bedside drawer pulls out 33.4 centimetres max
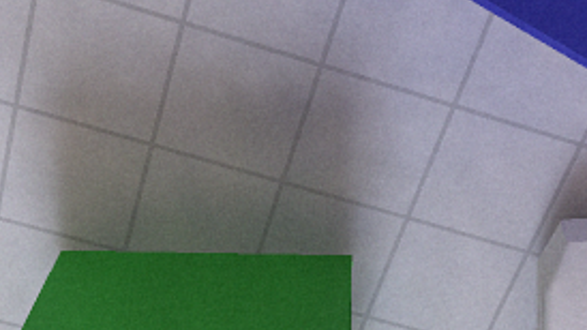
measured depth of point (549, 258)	10.7 centimetres
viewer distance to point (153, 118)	10.7 centimetres
